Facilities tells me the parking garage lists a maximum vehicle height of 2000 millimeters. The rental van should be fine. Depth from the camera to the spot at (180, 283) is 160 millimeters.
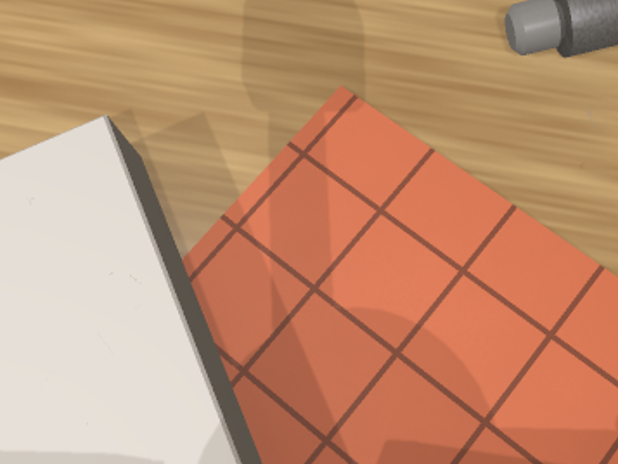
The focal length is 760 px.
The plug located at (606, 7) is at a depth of 164 millimeters.
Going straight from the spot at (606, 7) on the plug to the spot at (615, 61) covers 17 millimeters.
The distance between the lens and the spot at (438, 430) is 153 millimeters.
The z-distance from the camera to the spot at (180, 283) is 160 millimeters.
